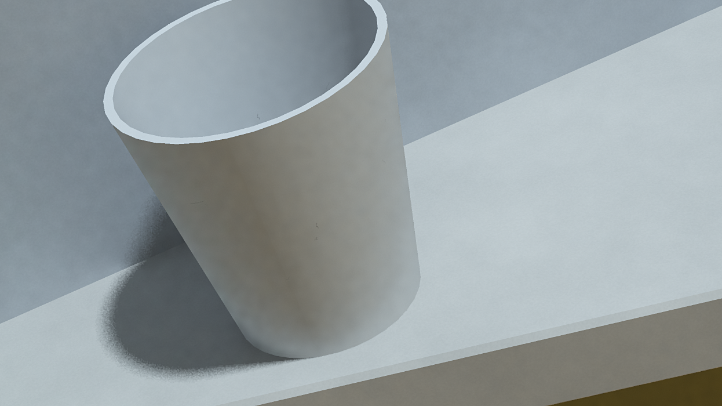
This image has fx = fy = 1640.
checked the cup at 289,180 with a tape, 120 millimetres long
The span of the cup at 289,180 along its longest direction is 120 millimetres.
